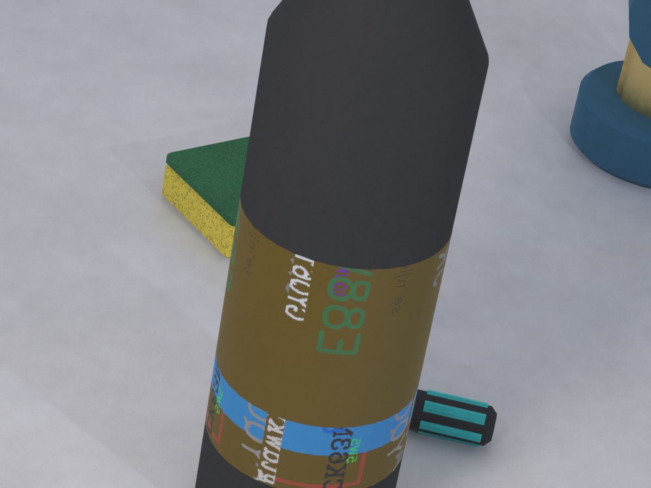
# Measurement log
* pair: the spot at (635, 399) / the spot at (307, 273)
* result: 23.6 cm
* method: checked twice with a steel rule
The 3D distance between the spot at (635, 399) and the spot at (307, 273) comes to 23.6 cm.
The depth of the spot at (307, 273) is 70.9 cm.
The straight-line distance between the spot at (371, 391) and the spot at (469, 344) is 17.8 cm.
